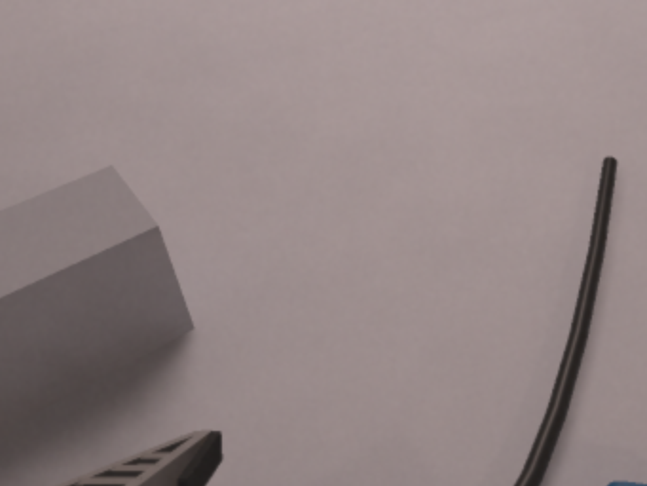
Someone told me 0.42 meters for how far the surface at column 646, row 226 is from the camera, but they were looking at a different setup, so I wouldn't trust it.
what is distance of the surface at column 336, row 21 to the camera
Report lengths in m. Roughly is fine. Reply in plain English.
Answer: The z-distance from the camera to the surface at column 336, row 21 is 0.5 meters.
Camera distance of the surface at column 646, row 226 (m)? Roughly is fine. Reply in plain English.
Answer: The surface at column 646, row 226 is at a depth of 0.31 meters.
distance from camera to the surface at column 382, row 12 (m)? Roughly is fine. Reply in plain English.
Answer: Relative to the camera, the surface at column 382, row 12 sits at a depth of 0.5 meters.
